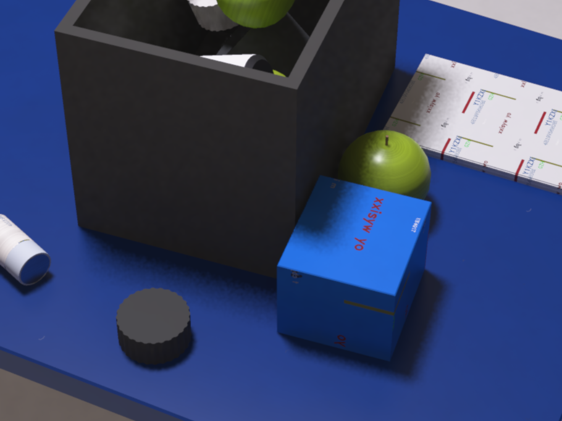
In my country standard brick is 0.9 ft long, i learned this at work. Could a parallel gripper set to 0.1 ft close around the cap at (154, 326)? no
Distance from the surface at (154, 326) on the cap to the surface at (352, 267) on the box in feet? roughly 0.6 ft
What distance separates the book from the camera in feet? About 5 ft.
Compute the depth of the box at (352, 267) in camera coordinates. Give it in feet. Close to 4.2 ft.
